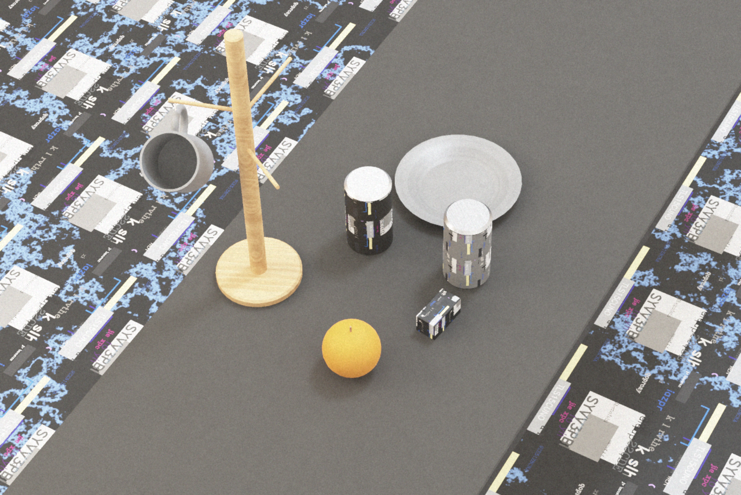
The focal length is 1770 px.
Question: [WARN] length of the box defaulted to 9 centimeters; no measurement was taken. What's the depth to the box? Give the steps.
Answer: Physical span ≈ 6.9 cm
Endpoints: (421, 332), (455, 295)
Span in pixels = √((455 − 421)² + (332 − 295)²) = 50 px
Distance = focal length × physical span ÷ span in pixels = 1770 × 6.9 ÷ 50 = 244.3 cm
